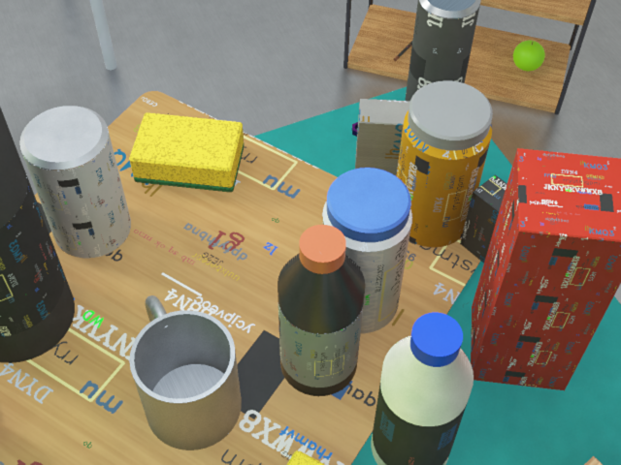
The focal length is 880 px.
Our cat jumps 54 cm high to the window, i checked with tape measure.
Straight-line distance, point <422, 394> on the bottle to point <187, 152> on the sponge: 34 cm.
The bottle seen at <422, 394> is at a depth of 54 cm.
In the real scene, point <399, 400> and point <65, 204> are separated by 31 cm, point to point.
